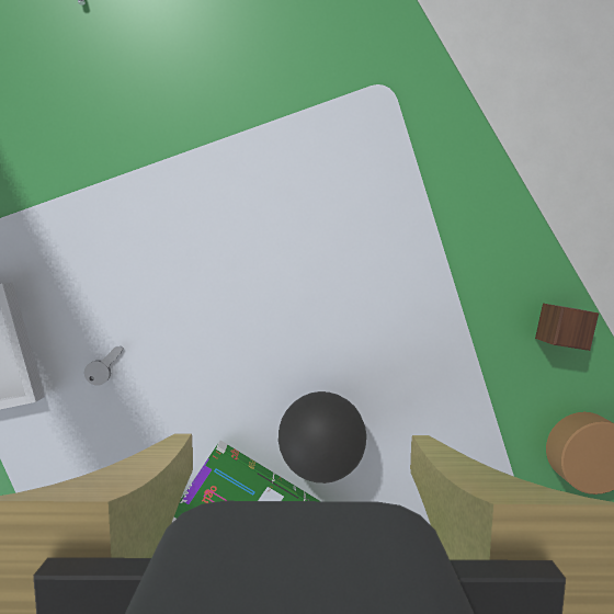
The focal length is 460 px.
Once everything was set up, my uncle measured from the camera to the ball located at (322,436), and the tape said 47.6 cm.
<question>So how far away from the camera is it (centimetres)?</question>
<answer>47.6 cm</answer>
